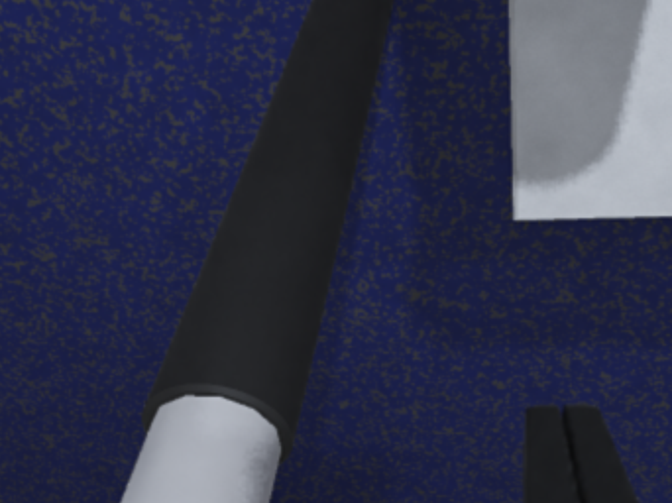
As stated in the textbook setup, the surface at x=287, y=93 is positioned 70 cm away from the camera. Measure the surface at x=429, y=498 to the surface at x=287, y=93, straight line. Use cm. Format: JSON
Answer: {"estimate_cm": 137.4}
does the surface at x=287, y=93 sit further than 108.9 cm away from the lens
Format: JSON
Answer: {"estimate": false}
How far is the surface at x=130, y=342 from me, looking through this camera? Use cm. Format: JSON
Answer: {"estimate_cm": 162.9}
